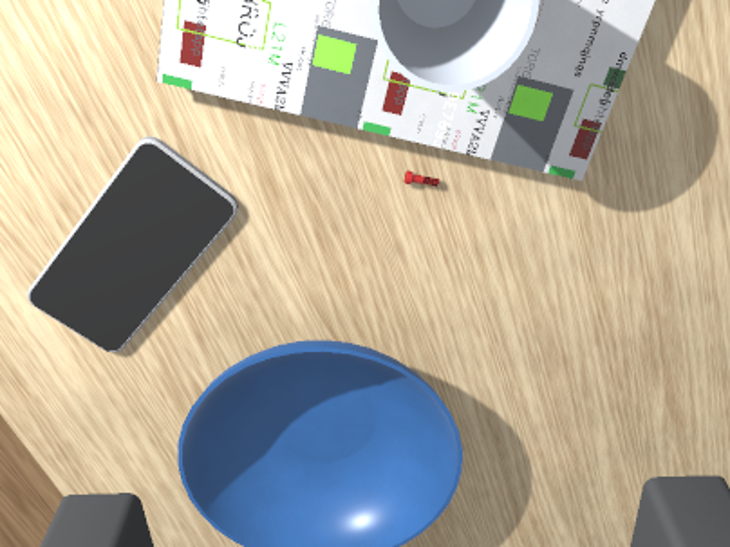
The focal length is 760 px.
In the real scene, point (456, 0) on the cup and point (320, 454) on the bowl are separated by 32.6 centimeters, point to point.
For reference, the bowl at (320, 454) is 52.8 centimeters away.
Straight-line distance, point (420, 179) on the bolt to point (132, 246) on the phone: 17.1 centimeters.
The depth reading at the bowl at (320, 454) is 52.8 centimeters.
